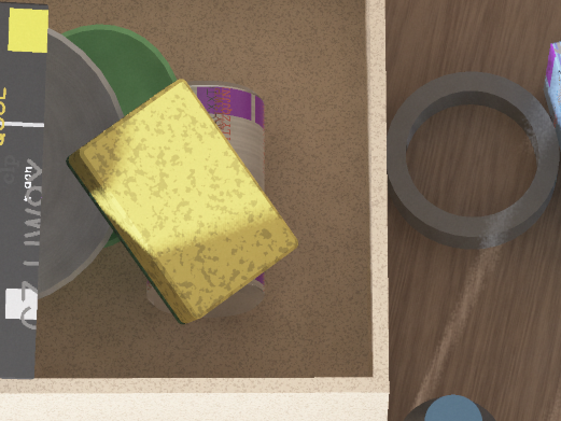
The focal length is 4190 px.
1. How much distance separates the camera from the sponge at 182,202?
7.4 feet
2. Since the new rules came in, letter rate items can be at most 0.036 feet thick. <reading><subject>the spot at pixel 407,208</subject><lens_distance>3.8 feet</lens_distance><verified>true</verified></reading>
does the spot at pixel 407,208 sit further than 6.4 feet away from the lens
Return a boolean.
False
